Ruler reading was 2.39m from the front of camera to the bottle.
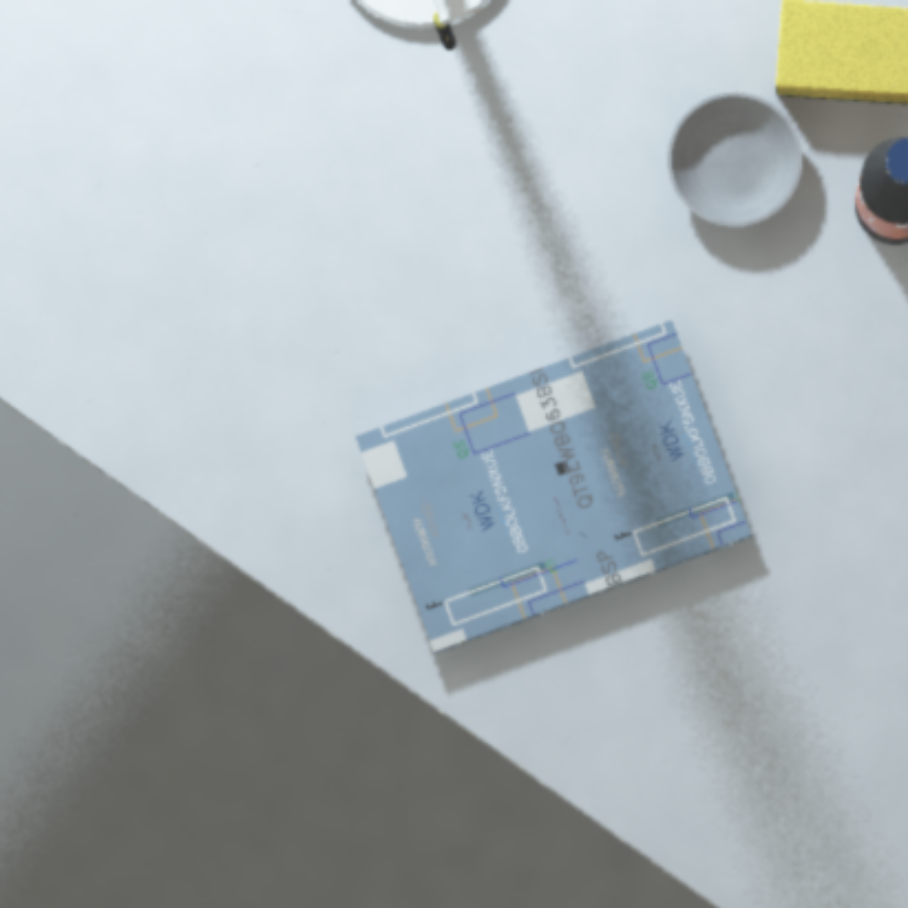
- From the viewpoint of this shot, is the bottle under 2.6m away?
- yes
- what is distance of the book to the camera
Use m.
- 2.51m
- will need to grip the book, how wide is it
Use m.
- 0.14m
